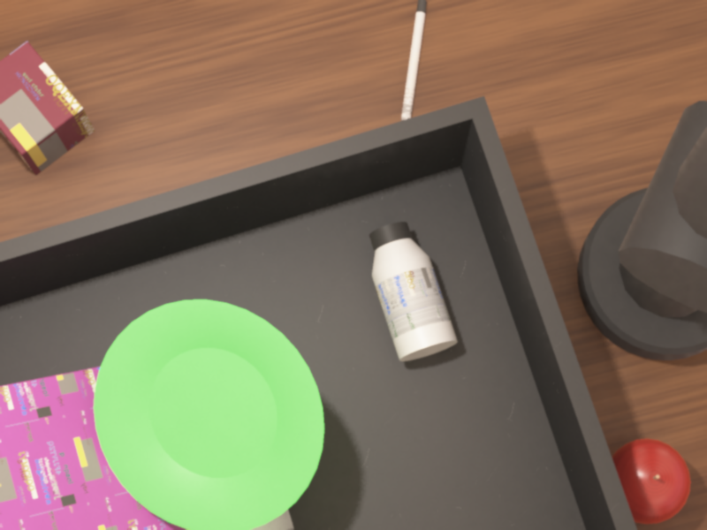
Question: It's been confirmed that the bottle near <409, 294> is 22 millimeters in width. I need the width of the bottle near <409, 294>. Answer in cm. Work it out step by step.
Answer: True size = 2.2 cm (your figure)
Answer: 2.2 cm
